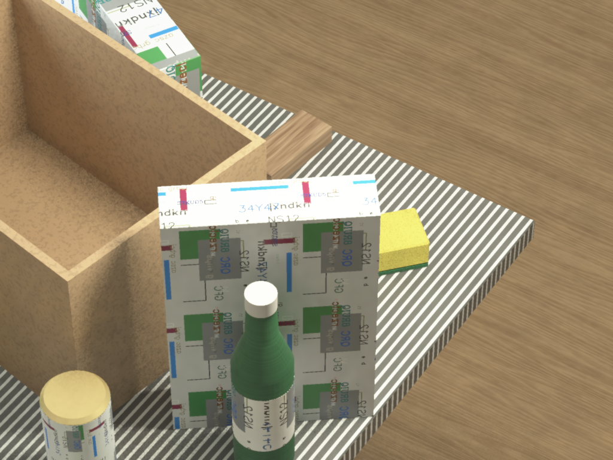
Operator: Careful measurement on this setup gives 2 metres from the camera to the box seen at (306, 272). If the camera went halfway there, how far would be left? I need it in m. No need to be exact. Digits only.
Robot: 1
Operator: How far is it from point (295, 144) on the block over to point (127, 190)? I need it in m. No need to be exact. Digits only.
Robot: 0.2
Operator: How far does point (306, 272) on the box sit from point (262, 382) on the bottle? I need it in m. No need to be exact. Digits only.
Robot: 0.1
